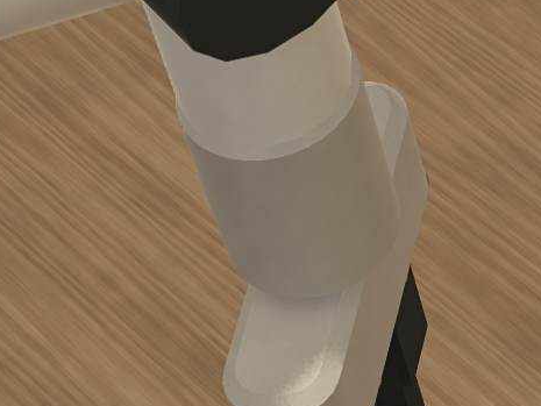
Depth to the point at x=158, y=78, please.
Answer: The z-distance from the camera to the point at x=158, y=78 is 233.7cm.
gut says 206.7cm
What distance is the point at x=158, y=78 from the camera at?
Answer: The camera is separated from the point at x=158, y=78 by 233.7cm.
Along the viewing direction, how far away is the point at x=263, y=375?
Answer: The camera is separated from the point at x=263, y=375 by 77.8cm.
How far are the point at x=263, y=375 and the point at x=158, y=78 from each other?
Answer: The Euclidean distance from the point at x=263, y=375 to the point at x=158, y=78 measures 156.8cm.
